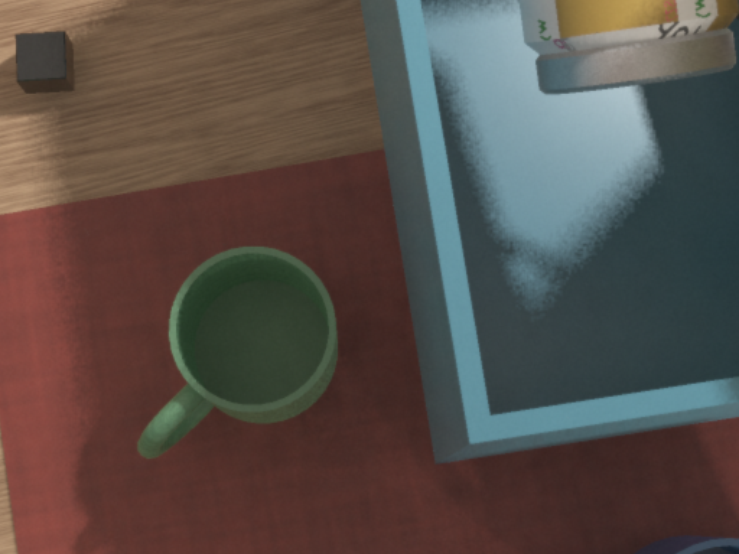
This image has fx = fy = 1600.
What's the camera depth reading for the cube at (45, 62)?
Around 29.4 in.
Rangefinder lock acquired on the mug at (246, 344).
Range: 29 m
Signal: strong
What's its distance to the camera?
About 29.4 in, going by the photo. Is 29 m a typo?
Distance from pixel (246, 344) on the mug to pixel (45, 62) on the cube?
Around 6.4 in.
